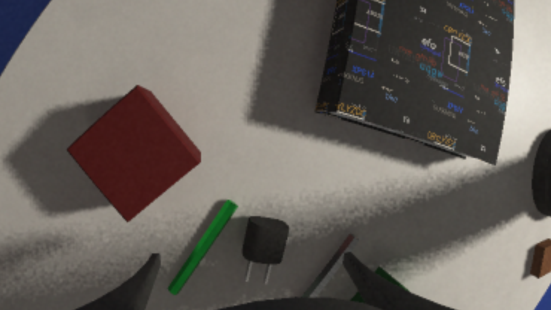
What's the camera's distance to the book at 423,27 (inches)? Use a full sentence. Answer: The distance between the lens and the book at 423,27 is 7.6 in.
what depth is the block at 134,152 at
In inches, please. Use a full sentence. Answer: The block at 134,152 is at a depth of 6 in.
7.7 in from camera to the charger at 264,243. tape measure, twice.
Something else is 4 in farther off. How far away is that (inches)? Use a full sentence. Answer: That would be 11.7 in.
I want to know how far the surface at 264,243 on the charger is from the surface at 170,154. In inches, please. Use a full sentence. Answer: Measured in 3D, the distance from the surface at 264,243 on the charger to the surface at 170,154 is 3.1 in.
